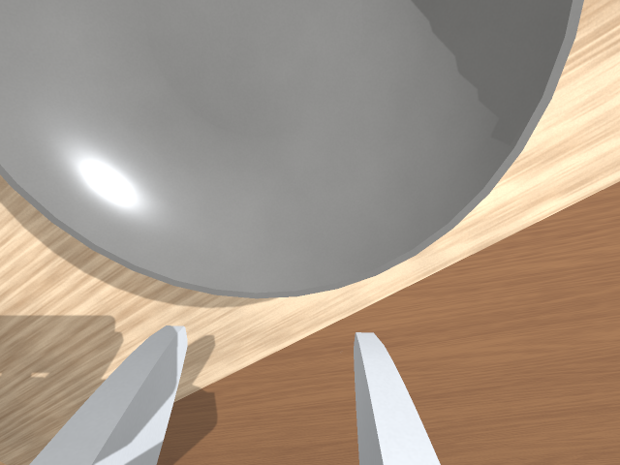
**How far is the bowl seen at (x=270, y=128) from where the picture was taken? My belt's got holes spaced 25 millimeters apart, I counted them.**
160 millimeters

